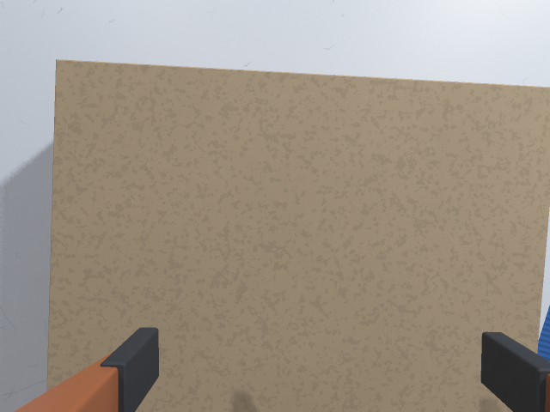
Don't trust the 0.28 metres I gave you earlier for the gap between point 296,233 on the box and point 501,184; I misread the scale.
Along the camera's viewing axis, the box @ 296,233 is 0.15 metres out.
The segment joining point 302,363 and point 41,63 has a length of 0.24 metres.
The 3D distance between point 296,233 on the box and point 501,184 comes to 0.1 metres.
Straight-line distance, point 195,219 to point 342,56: 0.14 metres.
